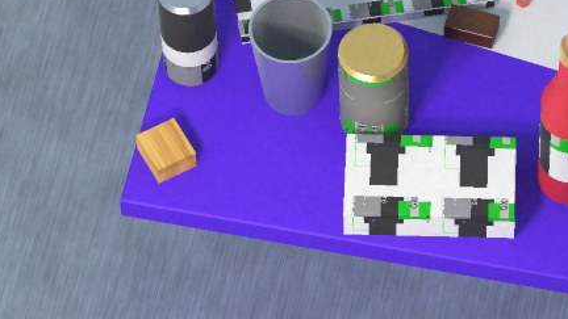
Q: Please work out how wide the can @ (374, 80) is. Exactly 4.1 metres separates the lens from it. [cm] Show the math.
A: Distance = 410.0 cm (given)
Edge pixels: (339, 79), (408, 79)
Apparent size = 408 - 339 = 69 px
Focal length ≈ 4340 px
True size = distance * apparent size / focal length = 410.0 * 69 / 4340 = 6.5 cm
